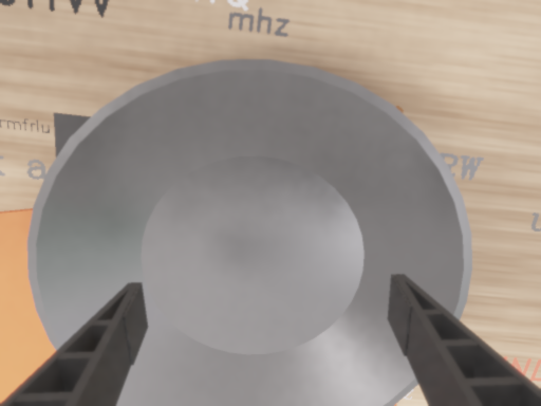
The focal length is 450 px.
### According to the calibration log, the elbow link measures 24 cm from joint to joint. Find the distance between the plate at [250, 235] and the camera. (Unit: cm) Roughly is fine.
17

